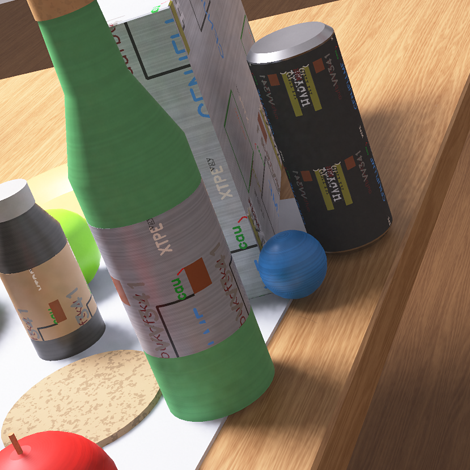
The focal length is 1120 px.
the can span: 0.14 meters.
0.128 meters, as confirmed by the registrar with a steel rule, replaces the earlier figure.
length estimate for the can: 0.128 meters.
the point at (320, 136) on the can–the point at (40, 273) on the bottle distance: 0.167 meters.
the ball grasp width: 0.036 meters.
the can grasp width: 0.047 meters.
